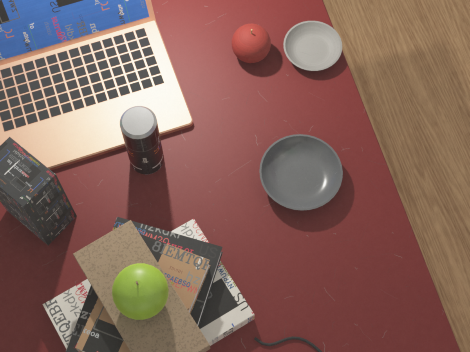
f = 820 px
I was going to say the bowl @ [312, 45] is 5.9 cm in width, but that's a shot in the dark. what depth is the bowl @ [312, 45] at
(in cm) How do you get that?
Actual size: about 9.6 cm
Edges: (283, 45), (342, 45)
Size in the image = 342 - 283 = 59 px
Depth = focal length * actual size / size in the image = 820 * 9.6 / 59 = 133.4 cm
